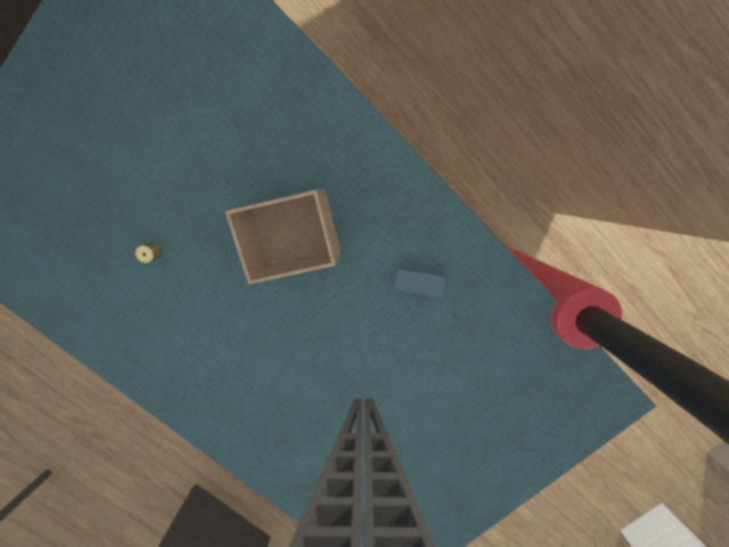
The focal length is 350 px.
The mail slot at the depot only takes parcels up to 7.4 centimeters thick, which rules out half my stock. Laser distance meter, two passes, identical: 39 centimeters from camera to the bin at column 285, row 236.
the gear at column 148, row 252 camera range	37.9 centimeters
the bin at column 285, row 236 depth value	39 centimeters
